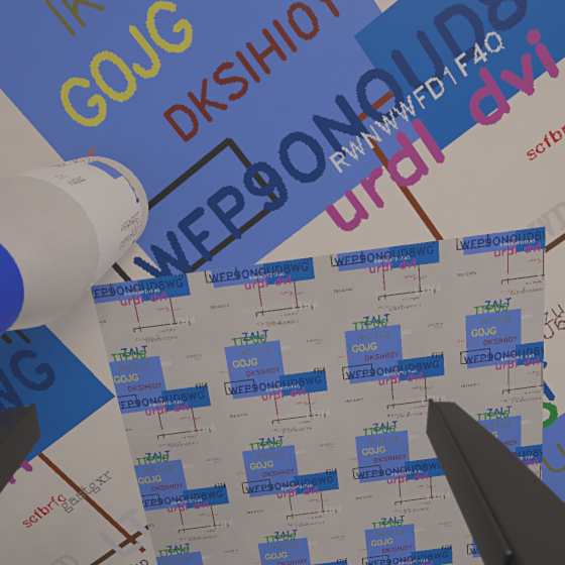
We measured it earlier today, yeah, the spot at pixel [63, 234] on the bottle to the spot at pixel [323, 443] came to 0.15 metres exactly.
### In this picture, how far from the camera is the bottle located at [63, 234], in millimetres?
124 mm

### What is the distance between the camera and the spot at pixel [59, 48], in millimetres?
185 mm

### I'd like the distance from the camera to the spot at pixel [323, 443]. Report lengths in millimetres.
233 mm

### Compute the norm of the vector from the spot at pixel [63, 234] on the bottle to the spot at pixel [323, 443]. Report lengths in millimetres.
150 mm

